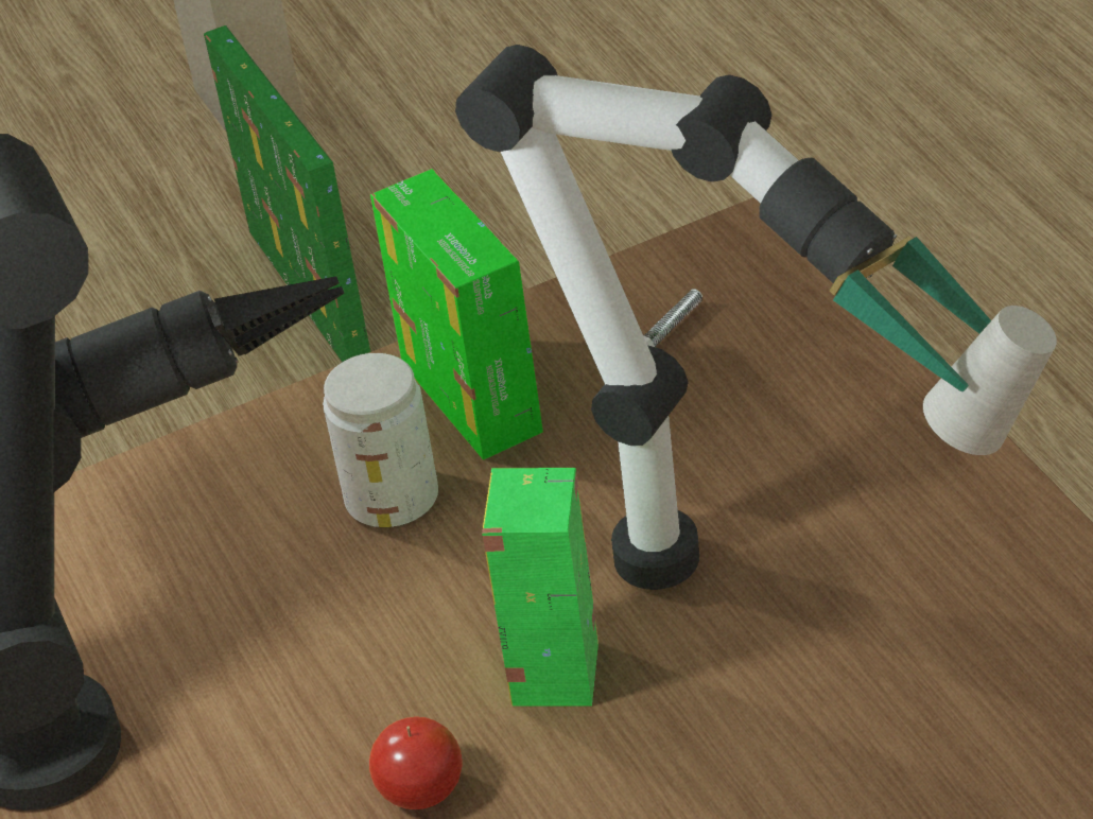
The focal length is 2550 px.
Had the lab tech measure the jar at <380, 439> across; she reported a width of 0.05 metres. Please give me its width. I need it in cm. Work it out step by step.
Actual size ≈ 5.0 cm (given)
So the width is 5.0 cm.
